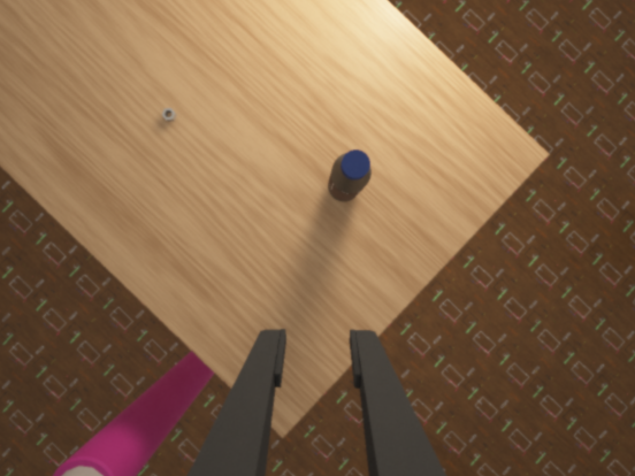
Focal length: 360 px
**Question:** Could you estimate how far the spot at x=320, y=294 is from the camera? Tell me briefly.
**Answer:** The depth at the spot at x=320, y=294 is 514mm.

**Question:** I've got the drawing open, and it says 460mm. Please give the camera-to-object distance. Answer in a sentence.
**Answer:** The z-distance from the camera to the spot at x=320, y=294 is 460mm.

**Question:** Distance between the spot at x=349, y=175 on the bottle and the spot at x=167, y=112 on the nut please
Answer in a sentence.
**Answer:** Measured point to point, the spot at x=349, y=175 on the bottle and the spot at x=167, y=112 on the nut are 268mm apart.

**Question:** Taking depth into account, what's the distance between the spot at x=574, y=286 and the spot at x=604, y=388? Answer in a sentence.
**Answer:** The straight-line distance between the spot at x=574, y=286 and the spot at x=604, y=388 is 368mm.

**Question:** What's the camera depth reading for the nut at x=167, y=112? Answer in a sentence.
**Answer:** The nut at x=167, y=112 has a depth from the camera of 458mm.

